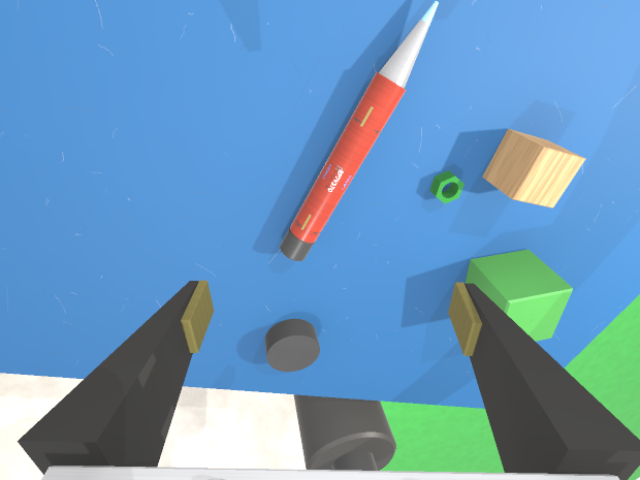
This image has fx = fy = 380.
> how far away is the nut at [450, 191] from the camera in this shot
232mm
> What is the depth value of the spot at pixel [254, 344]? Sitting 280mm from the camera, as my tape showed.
280mm
